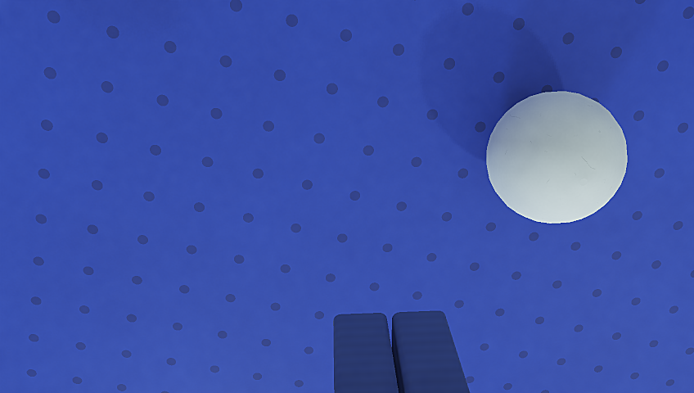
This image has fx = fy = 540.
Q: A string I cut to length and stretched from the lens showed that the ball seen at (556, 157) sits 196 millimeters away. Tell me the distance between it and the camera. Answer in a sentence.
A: The stated value is 196 millimeters.
